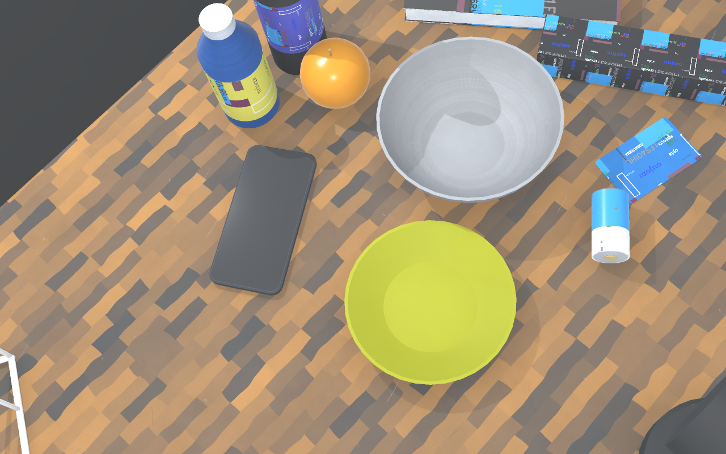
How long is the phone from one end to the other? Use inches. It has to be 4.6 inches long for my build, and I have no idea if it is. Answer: 5.8
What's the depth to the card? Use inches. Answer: 33
